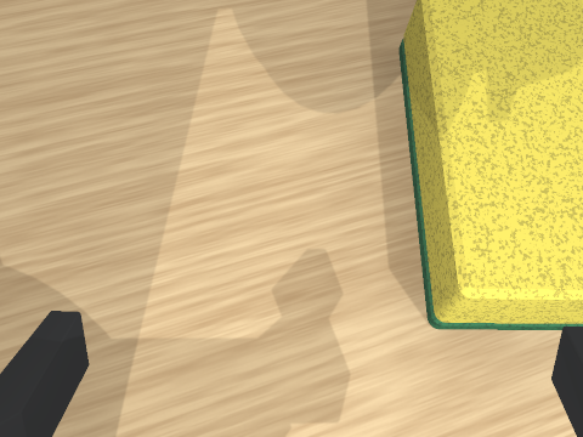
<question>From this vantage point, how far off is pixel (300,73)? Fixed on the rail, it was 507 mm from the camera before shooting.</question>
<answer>The depth is 507 mm.</answer>
